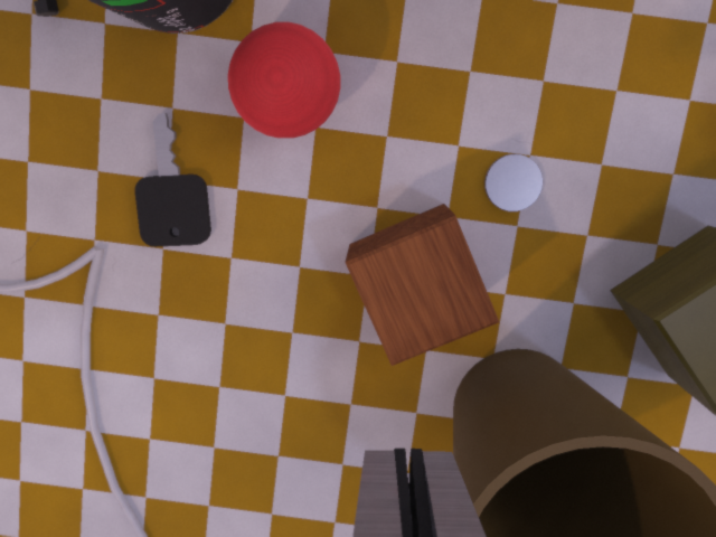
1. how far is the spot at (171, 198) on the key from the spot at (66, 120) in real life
Around 5.1 centimeters
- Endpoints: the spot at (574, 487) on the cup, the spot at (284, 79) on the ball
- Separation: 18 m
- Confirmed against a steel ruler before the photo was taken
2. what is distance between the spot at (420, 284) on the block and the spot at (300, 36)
Around 9.2 centimeters
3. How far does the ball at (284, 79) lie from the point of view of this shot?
Around 21.5 centimeters
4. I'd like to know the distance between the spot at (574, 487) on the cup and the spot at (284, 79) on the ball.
18 m can't be right. It looks like about 18.5 centimeters.
